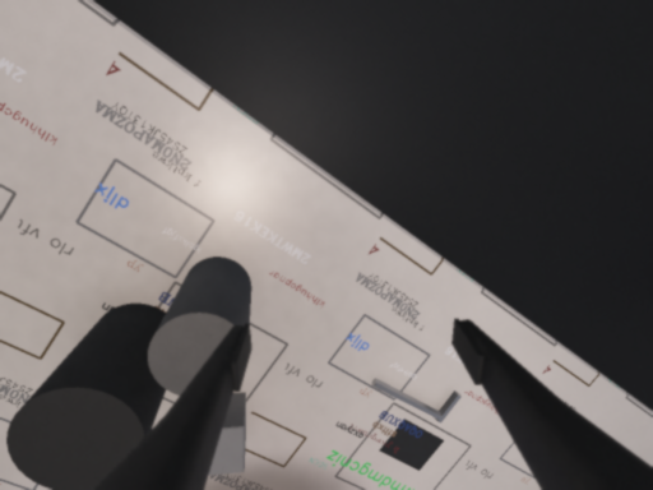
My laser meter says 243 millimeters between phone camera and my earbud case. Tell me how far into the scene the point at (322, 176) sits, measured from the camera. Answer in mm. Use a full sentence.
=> The z-distance from the camera to the point at (322, 176) is 242 millimeters.
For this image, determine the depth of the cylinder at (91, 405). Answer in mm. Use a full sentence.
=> The camera sees the cylinder at (91, 405) at a depth of 164 millimeters.
